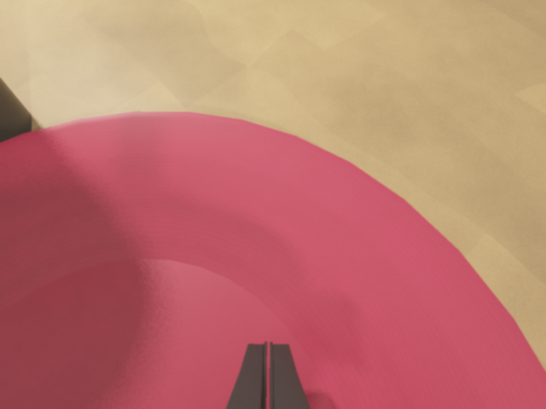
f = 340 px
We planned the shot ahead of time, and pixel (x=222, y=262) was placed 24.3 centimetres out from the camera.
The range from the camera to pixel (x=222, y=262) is 24.3 centimetres.
